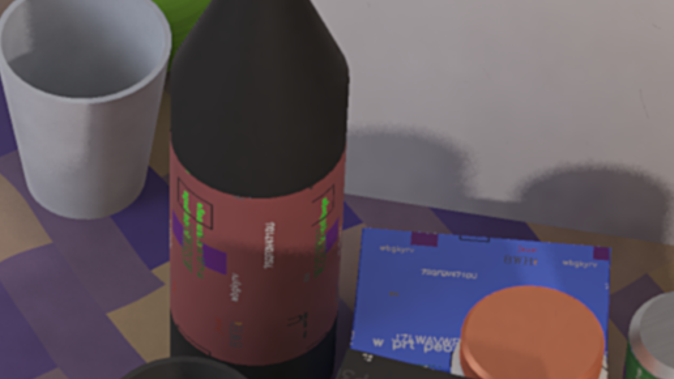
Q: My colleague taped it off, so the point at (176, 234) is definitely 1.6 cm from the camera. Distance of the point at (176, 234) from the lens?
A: 1.6 cm can't be right. It looks like about 1.64 metres.
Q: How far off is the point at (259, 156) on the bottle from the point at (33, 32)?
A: It's about 0.23 metres.
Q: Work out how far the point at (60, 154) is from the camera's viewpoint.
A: Its depth is about 1.74 metres.
